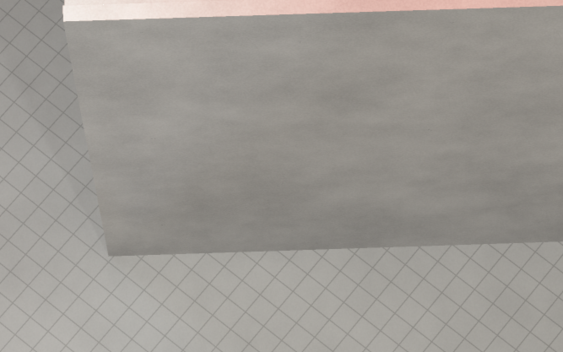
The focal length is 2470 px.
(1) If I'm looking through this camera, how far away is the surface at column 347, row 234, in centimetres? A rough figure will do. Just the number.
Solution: 116
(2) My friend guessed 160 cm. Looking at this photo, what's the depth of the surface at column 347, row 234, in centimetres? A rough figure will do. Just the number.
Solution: 116
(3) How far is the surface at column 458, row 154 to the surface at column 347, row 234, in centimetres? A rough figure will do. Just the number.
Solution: 12
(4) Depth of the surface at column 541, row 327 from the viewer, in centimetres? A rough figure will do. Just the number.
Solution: 117
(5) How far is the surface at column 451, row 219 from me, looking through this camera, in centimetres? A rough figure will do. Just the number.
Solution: 114
